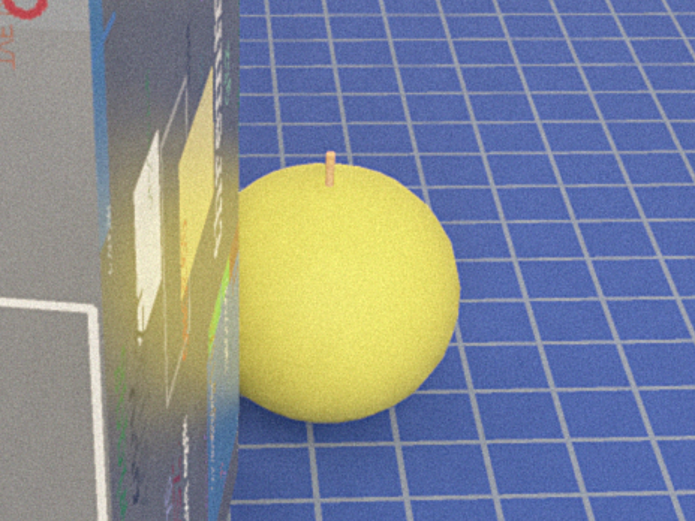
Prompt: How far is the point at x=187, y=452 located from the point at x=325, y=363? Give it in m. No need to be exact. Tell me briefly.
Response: I get 0.1 meters.

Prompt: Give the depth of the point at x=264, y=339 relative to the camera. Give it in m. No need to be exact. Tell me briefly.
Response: The point at x=264, y=339 sits about 0.51 meters away.

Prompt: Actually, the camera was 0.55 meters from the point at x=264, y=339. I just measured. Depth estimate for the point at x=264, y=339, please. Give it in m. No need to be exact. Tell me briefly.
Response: Using the given value, 0.55 meters.

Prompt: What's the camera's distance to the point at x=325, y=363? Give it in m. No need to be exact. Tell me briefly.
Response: That's 0.55 meters.

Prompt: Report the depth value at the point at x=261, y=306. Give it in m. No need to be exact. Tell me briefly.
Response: It's 0.55 meters away.

